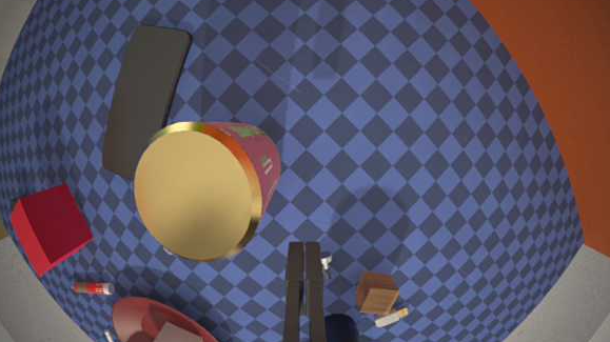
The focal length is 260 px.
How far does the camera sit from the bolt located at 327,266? ~23 cm.
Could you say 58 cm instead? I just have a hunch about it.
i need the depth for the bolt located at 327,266 ~23 cm.
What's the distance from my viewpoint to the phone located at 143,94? ~20 cm.
